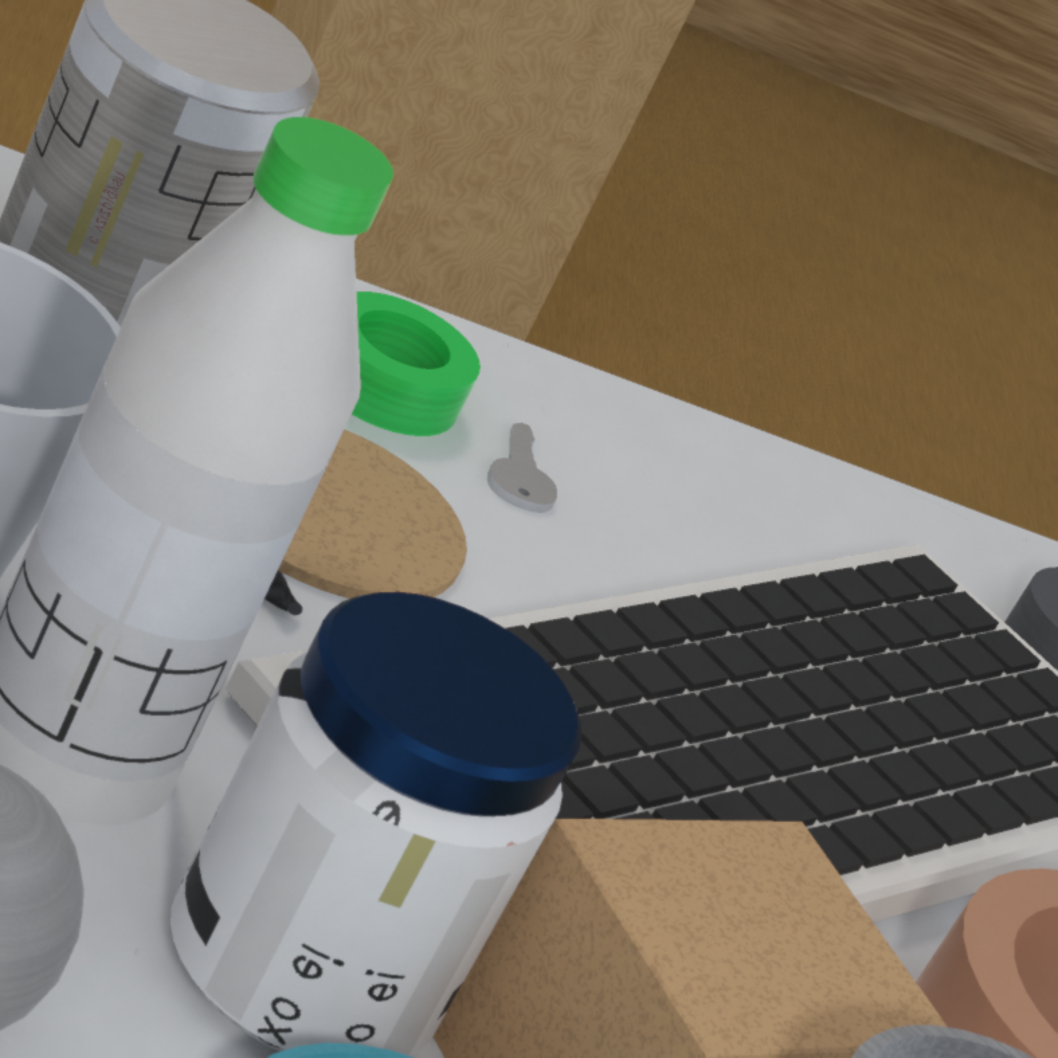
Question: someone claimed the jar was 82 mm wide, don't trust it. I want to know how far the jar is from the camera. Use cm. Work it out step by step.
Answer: True size ≈ 7.0 cm
Edge pixels: (244, 757), (505, 903)
Apparent size = √((505 − 244)² + (903 − 757)²) = 299 px
Focal length ≈ 3380 px
Distance = focal length × true size ÷ apparent size = 3380 × 7.0 ÷ 299 = 79.1 cm
